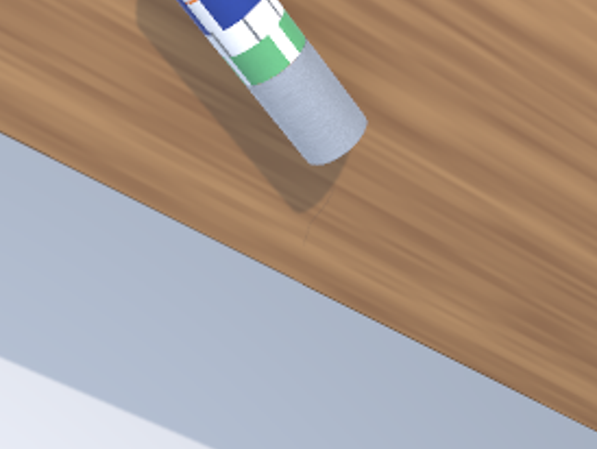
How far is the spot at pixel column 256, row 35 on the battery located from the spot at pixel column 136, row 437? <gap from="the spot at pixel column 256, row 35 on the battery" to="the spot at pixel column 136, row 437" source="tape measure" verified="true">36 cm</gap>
36 cm
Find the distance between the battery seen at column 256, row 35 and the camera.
~22 cm
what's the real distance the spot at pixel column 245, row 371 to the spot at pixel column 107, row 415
~11 cm
